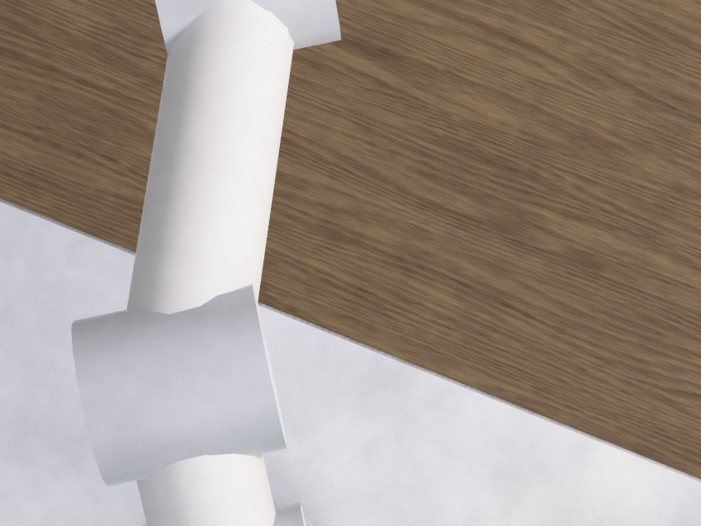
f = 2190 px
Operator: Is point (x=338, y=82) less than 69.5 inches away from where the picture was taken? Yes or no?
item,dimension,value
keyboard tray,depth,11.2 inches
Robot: no
